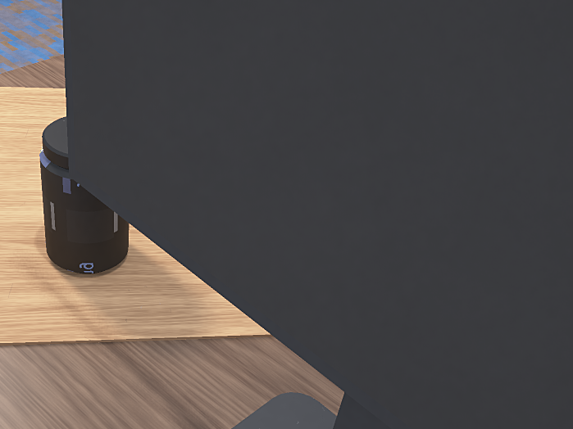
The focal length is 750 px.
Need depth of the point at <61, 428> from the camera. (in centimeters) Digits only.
52.9

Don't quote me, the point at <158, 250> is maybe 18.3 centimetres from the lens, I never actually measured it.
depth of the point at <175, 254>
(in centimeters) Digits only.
47.7

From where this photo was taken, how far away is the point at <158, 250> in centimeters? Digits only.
70.4

